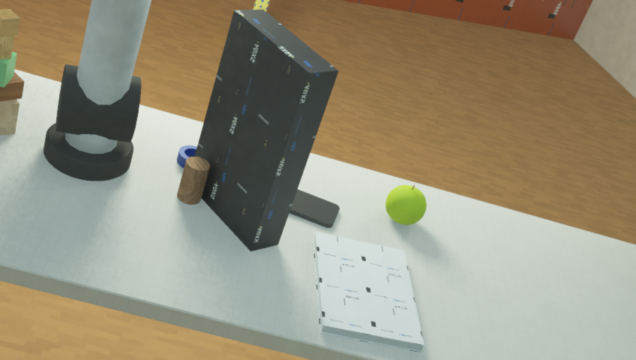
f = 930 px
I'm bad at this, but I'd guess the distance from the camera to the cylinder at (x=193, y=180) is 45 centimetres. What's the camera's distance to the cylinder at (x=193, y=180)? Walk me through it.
True size ≈ 7.7 cm
Edge pixels: (186, 203), (199, 157)
Size in the image = √((199 − 186)² + (203 − 157)²) = 48 px
Depth = focal length × true size / size in the image = 930 × 7.7 / 48 = 149.2 cm
